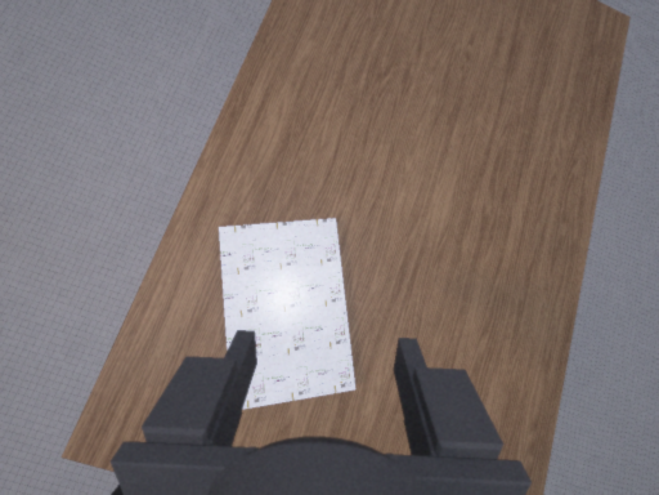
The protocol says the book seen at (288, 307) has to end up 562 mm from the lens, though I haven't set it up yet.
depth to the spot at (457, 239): 483 mm
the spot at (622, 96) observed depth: 1699 mm
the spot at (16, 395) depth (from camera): 1074 mm
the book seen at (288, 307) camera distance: 403 mm
